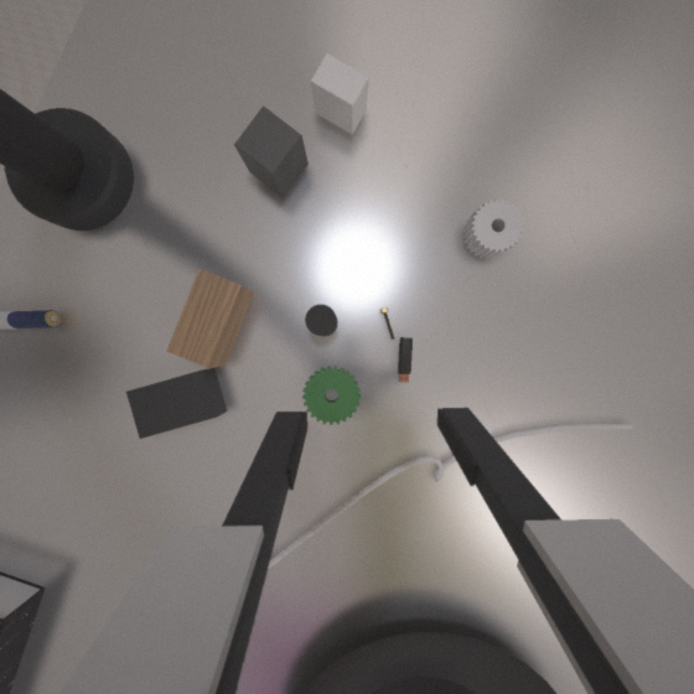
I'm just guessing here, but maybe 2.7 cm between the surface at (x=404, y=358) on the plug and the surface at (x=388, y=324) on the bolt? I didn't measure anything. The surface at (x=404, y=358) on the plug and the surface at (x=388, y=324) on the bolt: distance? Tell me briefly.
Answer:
Close to 3.2 cm.
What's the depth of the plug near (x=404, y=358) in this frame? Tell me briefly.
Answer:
24 cm, roughly.
